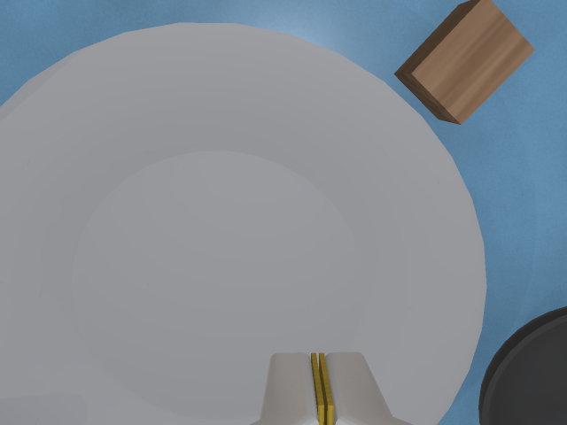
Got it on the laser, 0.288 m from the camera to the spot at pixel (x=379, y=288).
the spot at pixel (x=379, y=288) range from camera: 0.288 m
